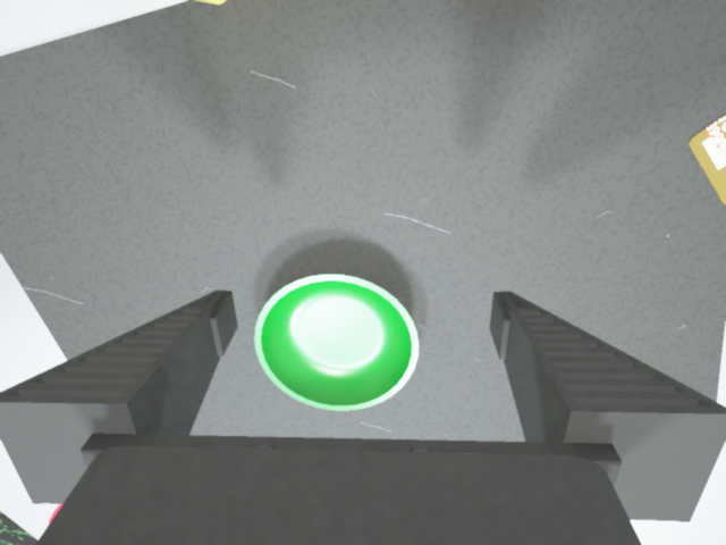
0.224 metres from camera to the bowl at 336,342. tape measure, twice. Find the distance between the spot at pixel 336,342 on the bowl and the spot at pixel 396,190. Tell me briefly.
Straight line: 0.077 metres.

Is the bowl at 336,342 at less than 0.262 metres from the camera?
Yes

